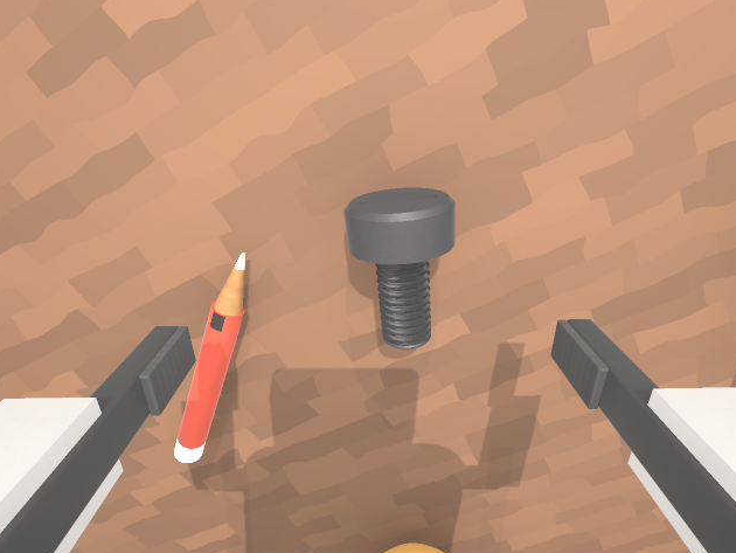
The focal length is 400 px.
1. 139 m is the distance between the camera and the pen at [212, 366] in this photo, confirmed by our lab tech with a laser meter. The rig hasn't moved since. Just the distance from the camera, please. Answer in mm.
It looks closer to 139 mm, so I'd double-check that 139 m.
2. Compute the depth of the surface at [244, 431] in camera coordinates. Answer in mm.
166 mm
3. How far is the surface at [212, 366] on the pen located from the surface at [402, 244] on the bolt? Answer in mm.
84 mm
